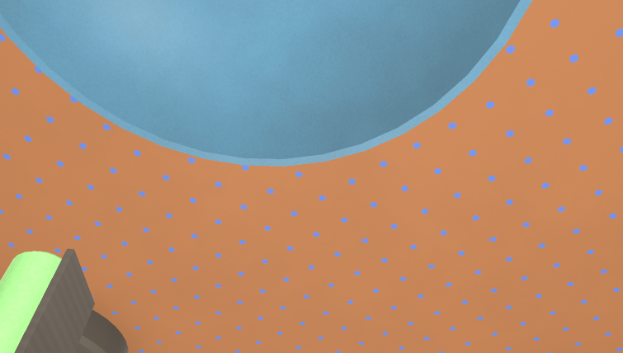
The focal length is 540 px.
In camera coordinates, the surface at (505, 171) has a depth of 235 mm.
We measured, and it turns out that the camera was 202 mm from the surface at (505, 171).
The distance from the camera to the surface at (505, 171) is 202 mm.
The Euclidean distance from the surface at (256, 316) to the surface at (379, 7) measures 170 mm.
